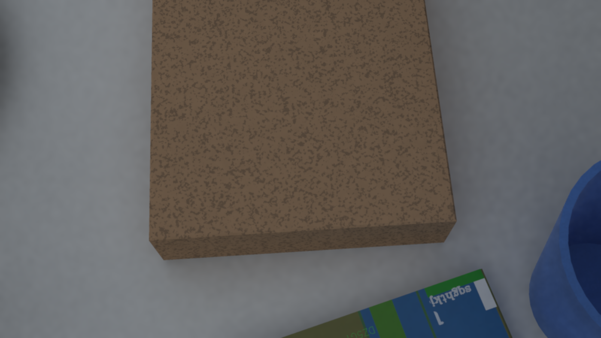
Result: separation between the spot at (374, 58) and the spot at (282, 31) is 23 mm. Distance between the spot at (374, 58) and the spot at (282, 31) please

23 mm

